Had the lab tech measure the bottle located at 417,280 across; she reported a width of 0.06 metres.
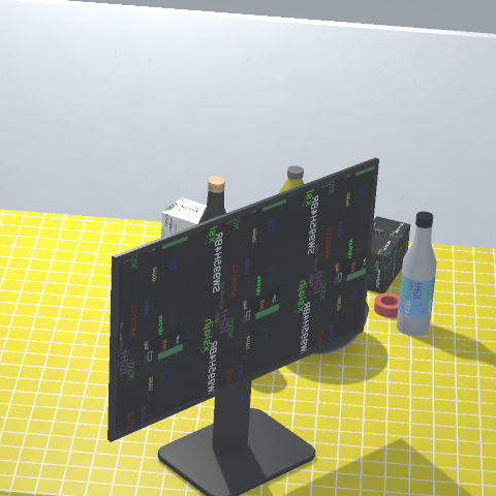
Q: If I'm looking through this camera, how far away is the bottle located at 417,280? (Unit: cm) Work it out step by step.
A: Physical size ~ 6.0 cm, as given
Edges: (402, 272), (435, 275)
Size in the image = sqrt((435 - 402)**2 + (275 - 272)**2) = 33 px
Focal length ~ 2150 px
Distance from the camera = focal length * physical size / size in the image = 2150 * 6.0 / 33 = 390.9 cm
